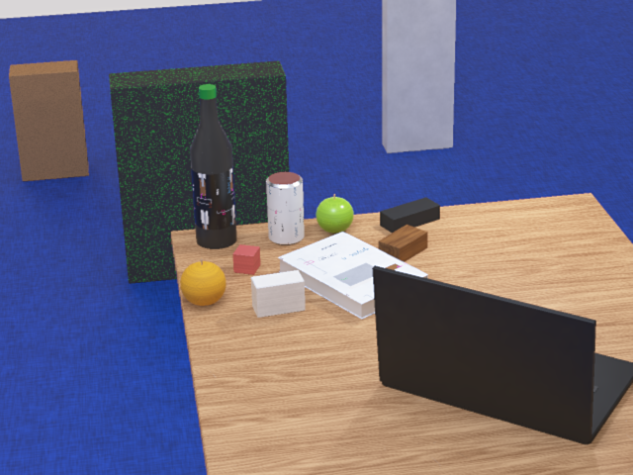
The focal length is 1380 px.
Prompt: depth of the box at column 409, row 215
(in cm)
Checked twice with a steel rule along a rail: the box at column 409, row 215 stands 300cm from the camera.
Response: 300cm

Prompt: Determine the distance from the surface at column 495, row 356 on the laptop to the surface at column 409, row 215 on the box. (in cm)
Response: 76cm

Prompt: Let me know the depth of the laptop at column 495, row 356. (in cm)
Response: 229cm

